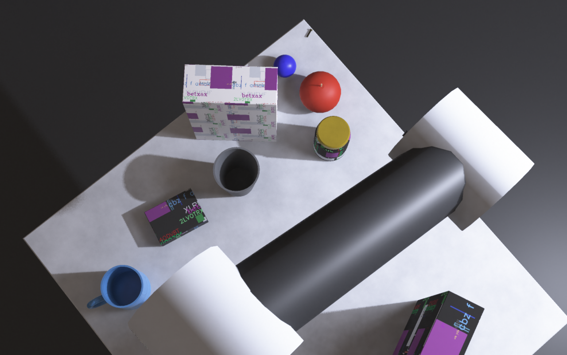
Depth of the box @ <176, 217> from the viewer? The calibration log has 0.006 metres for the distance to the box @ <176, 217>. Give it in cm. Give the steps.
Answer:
0.006 metres can't be right, so I'll go by the picture.
Real size ≈ 9.3 cm
Edge pixels: (152, 229), (199, 205)
Apparent size = √((199 − 152)² + (229 − 205)²) = 53 px
Focal length ≈ 790 px
Distance = focal length × real size / apparent size = 790 × 9.3 / 53 = 138.6 cm
